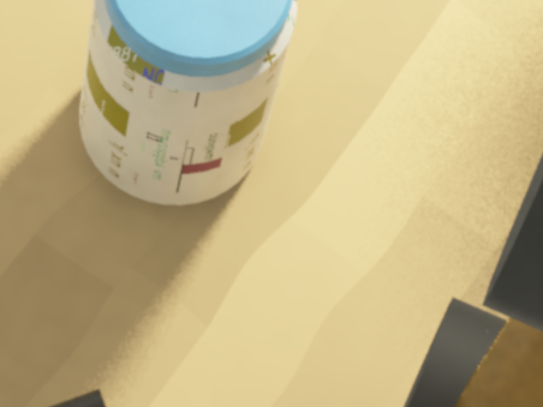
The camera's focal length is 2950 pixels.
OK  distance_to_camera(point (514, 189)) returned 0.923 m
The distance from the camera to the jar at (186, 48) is 0.814 m.
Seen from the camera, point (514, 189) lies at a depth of 0.923 m.
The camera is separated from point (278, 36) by 0.827 m.
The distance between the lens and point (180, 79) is 0.824 m.
